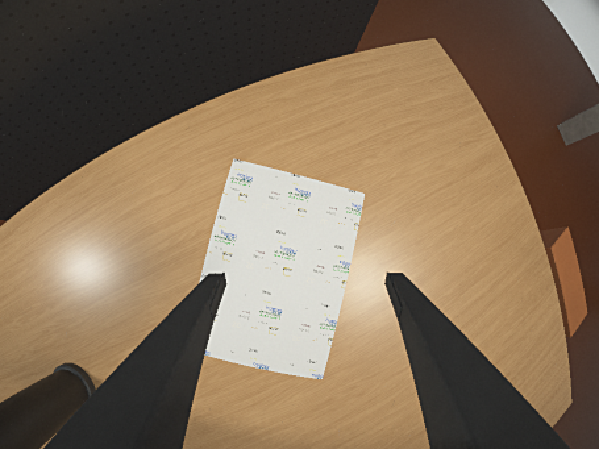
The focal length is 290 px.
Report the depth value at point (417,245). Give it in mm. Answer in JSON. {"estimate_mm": 445}
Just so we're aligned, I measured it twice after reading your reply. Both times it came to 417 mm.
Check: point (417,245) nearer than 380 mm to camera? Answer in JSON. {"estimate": false}
